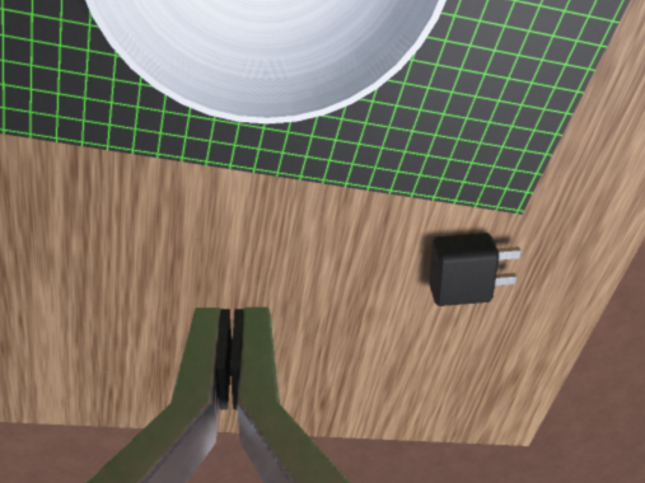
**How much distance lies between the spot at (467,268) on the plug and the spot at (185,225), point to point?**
roughly 17.7 cm

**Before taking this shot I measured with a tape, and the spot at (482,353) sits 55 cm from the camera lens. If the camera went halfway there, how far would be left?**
27.5 cm

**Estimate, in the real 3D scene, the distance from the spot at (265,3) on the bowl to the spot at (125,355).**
roughly 27.7 cm

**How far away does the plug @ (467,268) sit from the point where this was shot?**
roughly 46.2 cm

